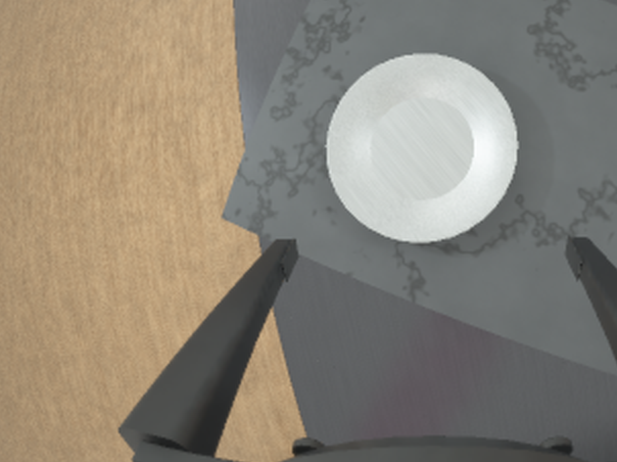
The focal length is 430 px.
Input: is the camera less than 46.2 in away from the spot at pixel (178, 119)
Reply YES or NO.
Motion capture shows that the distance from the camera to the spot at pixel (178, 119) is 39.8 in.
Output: YES.
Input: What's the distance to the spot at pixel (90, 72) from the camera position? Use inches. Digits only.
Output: 45.7
